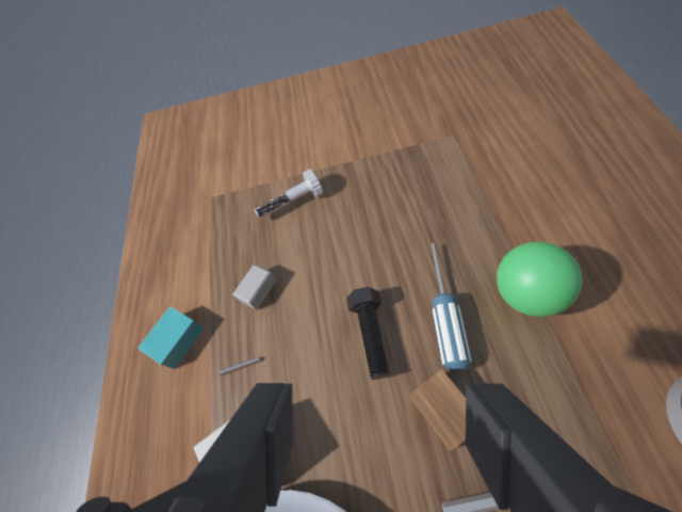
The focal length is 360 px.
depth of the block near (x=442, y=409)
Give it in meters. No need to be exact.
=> Maybe 0.25 m.
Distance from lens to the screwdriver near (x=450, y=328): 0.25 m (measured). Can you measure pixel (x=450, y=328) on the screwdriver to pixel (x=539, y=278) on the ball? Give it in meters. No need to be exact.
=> I get 0.07 m.
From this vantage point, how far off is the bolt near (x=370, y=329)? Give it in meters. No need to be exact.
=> It's 0.26 m away.
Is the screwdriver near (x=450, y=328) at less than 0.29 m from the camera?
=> Yes
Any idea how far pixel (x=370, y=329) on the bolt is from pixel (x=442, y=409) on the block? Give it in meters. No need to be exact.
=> 0.07 m
